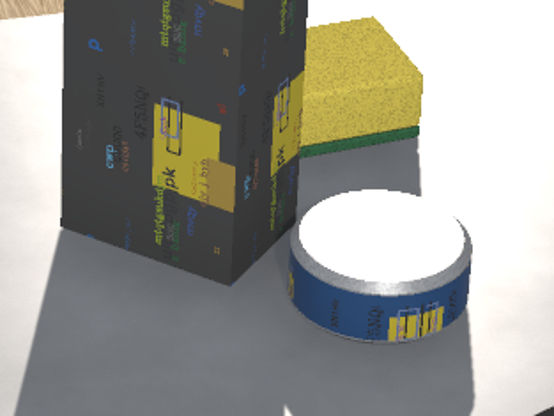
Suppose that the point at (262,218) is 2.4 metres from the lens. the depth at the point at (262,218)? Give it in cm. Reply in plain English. It's 240 centimeters away.
